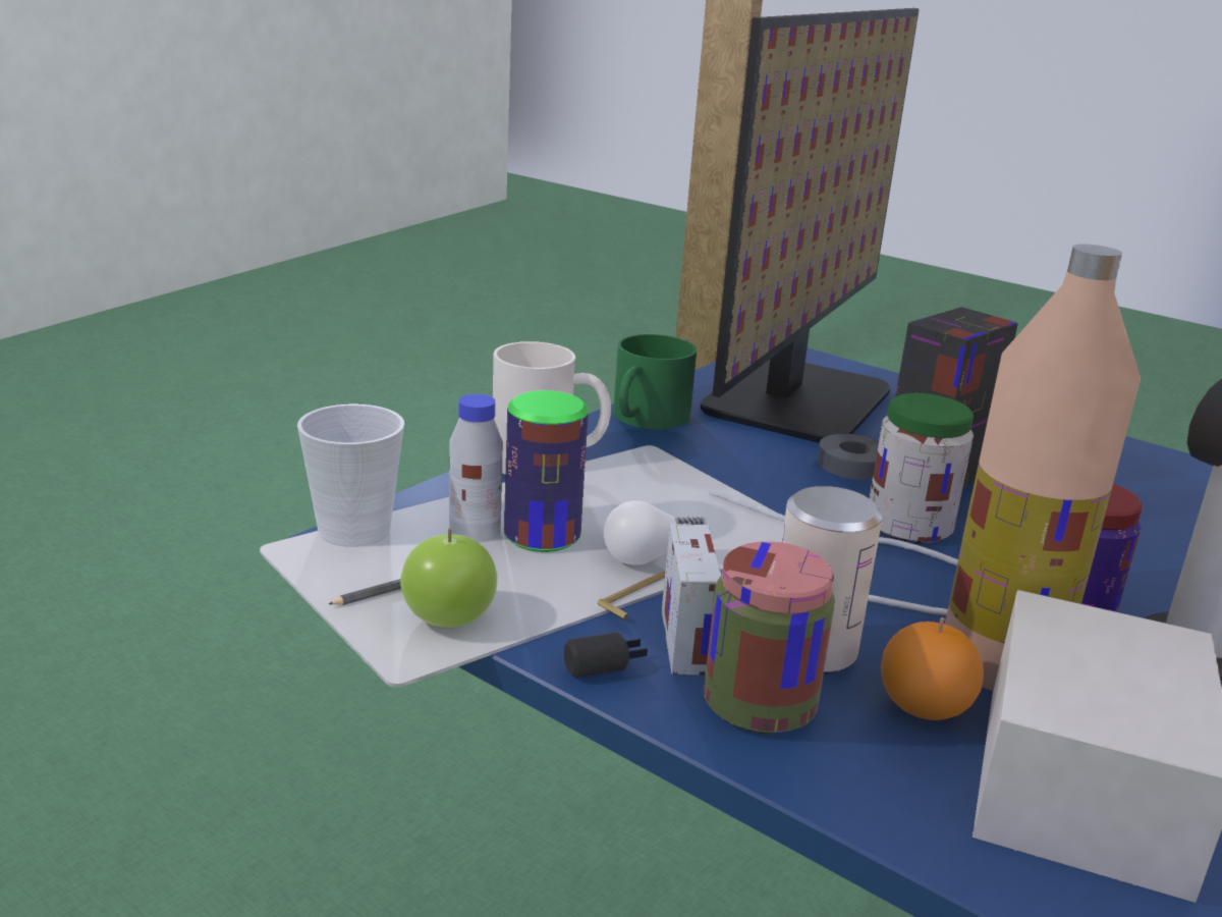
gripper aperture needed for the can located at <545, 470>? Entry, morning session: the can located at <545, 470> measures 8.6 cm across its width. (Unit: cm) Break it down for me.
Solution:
Real size ~ 8.6 cm, as given
No estimate is needed, so the answer is 8.6 cm.
